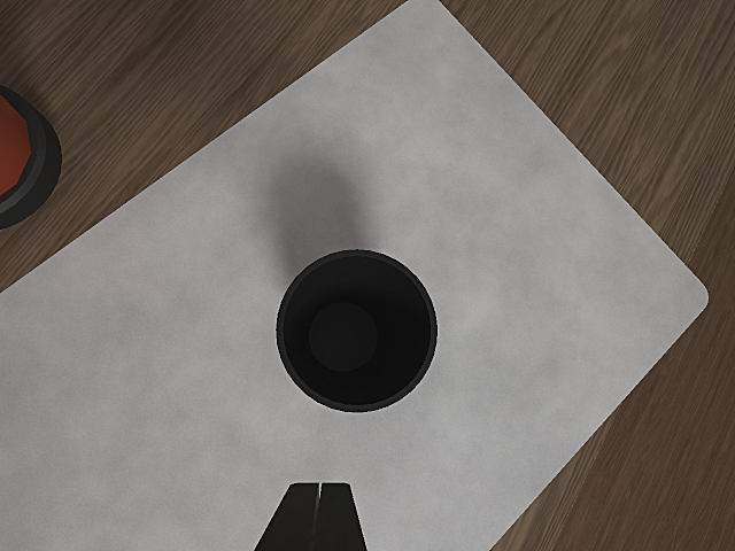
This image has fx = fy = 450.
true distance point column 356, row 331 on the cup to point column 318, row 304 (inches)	1.4
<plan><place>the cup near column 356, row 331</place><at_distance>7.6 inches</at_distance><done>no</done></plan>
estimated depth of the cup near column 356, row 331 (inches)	11.2
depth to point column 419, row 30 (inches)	13
